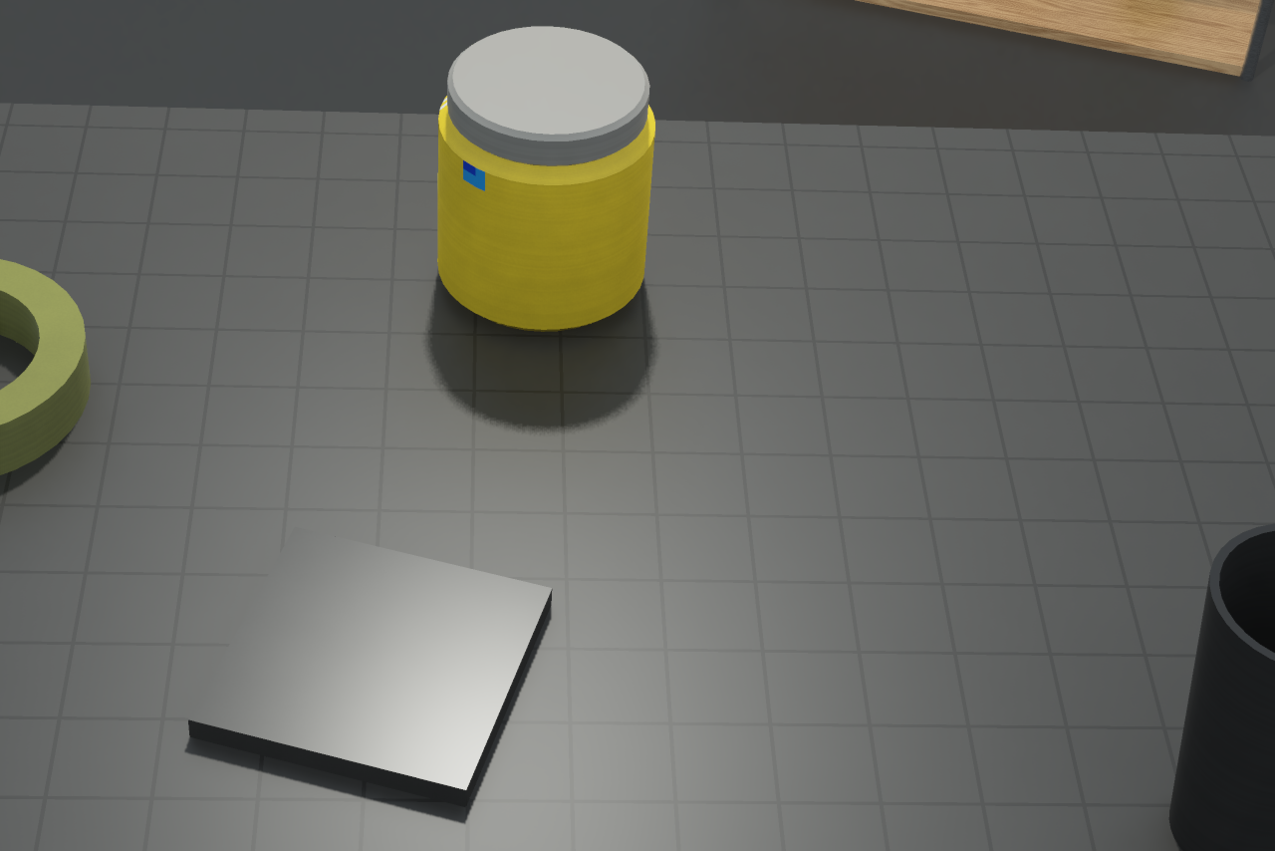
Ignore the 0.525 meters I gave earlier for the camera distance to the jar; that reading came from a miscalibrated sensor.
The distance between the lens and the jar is 0.946 meters.
